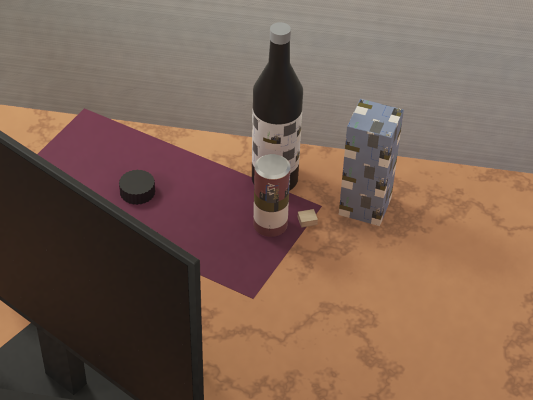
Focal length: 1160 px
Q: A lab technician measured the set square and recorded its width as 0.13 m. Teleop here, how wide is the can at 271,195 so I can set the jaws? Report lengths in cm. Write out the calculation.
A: Depth ≈ 173.3 cm
Edge pixels: (254, 195), (288, 196)
Span in pixels = √((288 - 254)² + (196 - 195)²) = 34 px
True span = depth · span in pixels / focal length = 173.3 · 34 / 1160 = 5.1 cm
